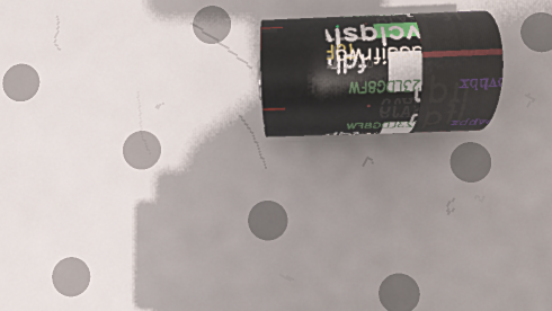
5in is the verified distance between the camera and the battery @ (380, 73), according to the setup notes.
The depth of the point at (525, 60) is 6.2in.
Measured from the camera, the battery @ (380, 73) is 5in away.
